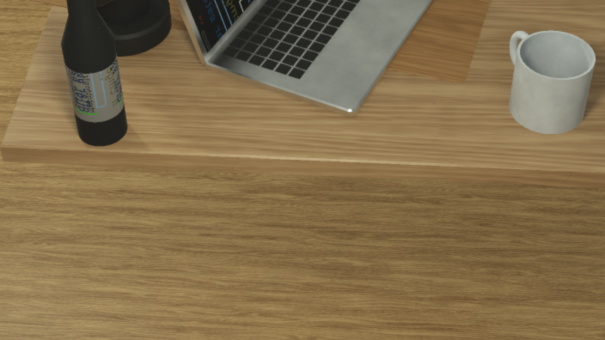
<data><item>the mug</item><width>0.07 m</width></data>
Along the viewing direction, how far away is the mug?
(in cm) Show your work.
Actual size = 7.0 cm (given)
Edge pixels: (512, 81), (590, 82)
Apparent size = √((590 - 512)² + (82 - 81)²) = 78 px
Focal length ≈ 1140 px
Distance = focal length · actual size / apparent size = 1140 · 7.0 / 78 = 102.3 cm
